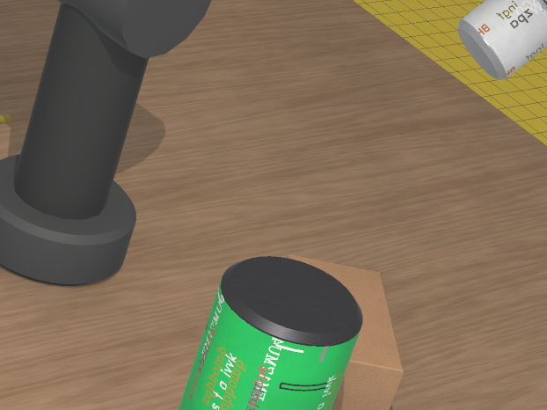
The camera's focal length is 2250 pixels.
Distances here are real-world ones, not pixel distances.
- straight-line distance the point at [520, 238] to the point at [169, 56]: 0.277 m
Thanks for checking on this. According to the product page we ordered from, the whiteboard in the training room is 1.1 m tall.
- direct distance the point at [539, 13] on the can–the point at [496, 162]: 0.11 m
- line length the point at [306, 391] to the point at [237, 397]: 0.035 m
